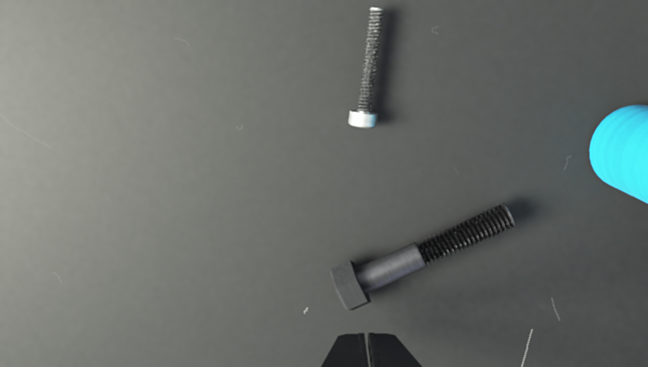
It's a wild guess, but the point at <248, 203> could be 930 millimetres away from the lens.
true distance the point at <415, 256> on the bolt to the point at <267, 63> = 67 millimetres
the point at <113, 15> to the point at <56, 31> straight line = 16 millimetres
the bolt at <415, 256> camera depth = 150 millimetres
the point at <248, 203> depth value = 157 millimetres
